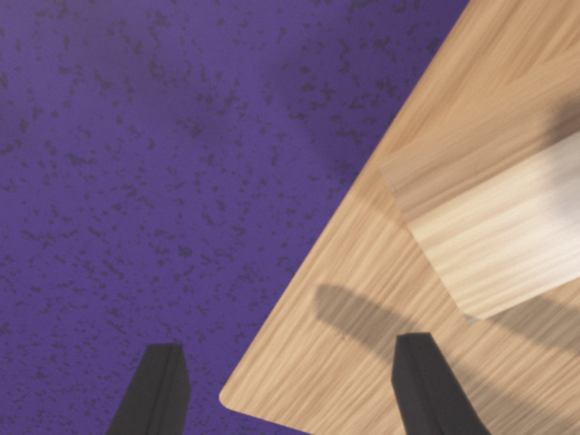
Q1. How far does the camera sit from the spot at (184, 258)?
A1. Approx. 13.7cm

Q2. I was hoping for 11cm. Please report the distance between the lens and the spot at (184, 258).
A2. Approx. 13.7cm

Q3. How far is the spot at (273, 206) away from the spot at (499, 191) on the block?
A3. Approx. 6.3cm

